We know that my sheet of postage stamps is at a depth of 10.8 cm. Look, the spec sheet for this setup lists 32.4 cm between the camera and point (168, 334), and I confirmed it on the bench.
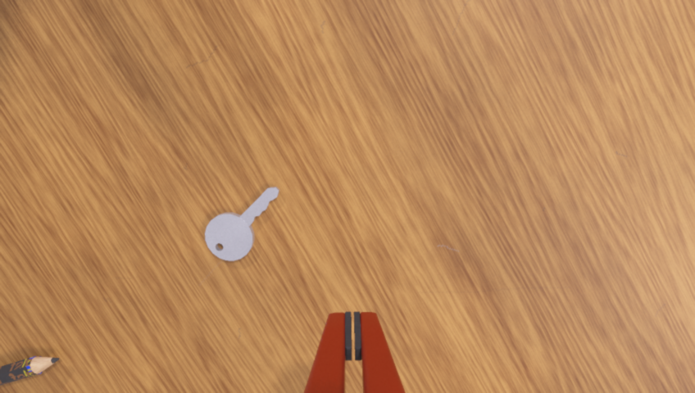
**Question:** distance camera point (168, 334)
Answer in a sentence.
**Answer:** Seen from the camera, point (168, 334) lies at a depth of 32.4 cm.

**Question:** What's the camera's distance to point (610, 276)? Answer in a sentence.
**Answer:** Relative to the camera, point (610, 276) sits at a depth of 28.6 cm.

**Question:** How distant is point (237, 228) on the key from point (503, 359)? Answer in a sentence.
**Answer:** Measured point to point, point (237, 228) on the key and point (503, 359) are 18.2 cm apart.

